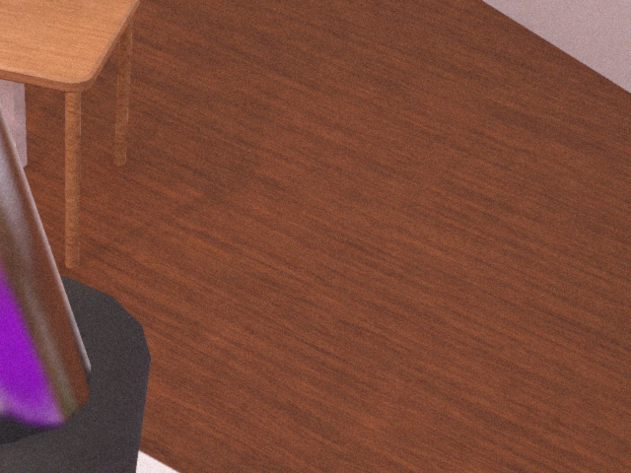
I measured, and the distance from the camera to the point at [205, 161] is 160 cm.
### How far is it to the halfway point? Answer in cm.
80 cm

